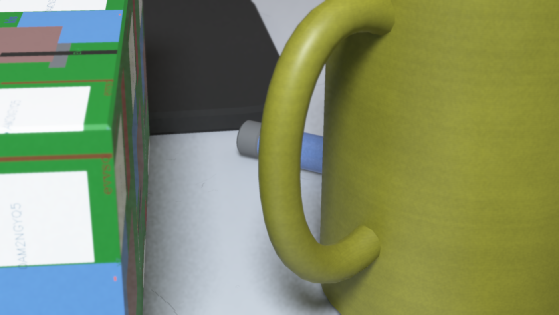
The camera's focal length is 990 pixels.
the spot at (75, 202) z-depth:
20 cm.
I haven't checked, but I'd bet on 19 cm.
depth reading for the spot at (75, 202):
20 cm.
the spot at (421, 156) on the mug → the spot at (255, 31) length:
25 cm.
